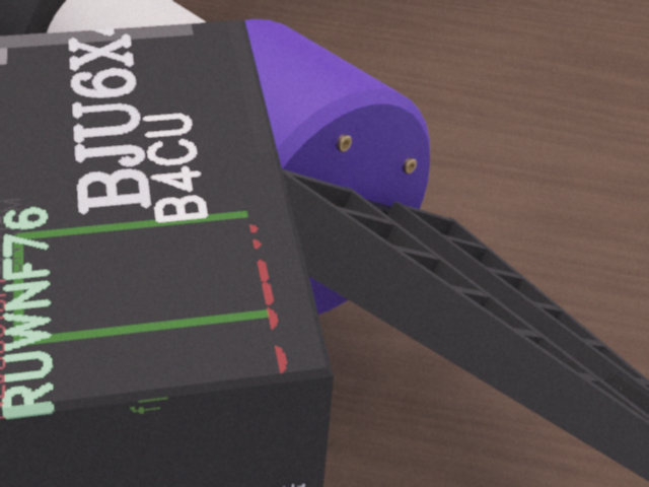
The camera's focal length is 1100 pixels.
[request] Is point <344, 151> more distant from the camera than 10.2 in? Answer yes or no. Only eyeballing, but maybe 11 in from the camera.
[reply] yes
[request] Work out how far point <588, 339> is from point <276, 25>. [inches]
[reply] about 5.3 in
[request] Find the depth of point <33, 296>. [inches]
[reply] about 5.4 in
